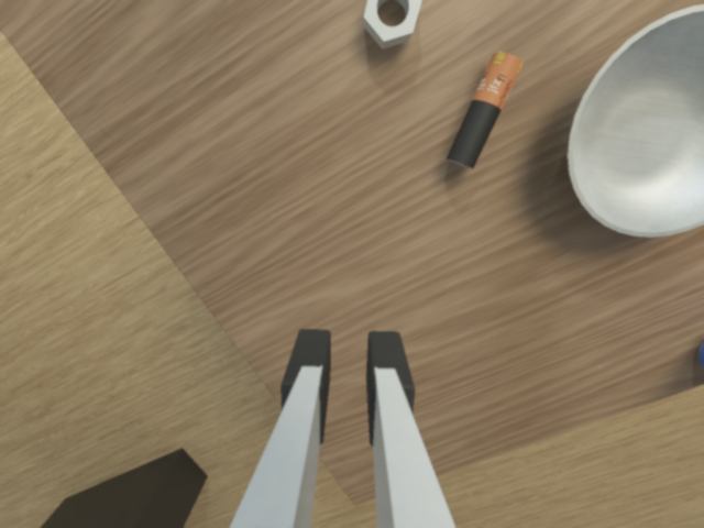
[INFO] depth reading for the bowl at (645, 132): 23.1 cm
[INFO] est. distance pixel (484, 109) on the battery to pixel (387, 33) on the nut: 7.9 cm
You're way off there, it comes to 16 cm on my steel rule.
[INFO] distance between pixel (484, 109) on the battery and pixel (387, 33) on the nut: 16 cm
